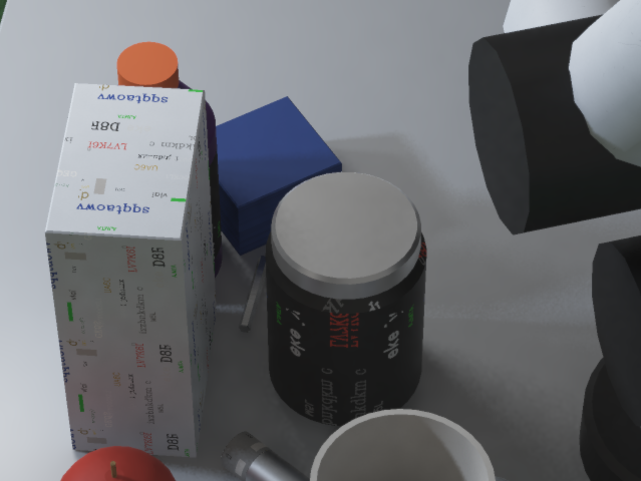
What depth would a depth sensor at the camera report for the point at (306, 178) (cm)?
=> 133.8 cm
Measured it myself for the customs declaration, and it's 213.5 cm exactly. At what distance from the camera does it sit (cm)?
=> 213.5 cm
